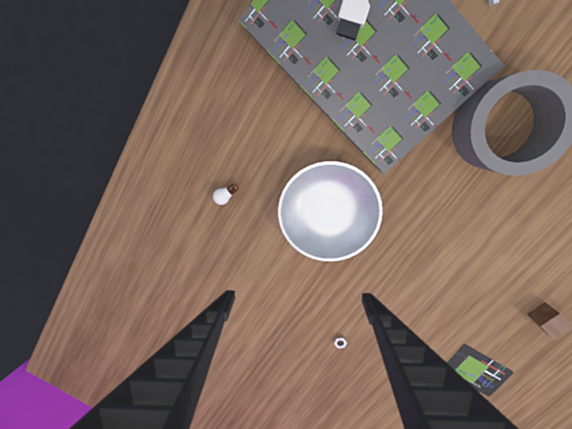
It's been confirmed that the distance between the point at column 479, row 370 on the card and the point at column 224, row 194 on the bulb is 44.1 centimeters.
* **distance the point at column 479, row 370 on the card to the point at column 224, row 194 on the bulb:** 44.1 centimeters
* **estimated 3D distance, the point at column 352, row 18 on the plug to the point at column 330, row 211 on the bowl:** 21.4 centimeters
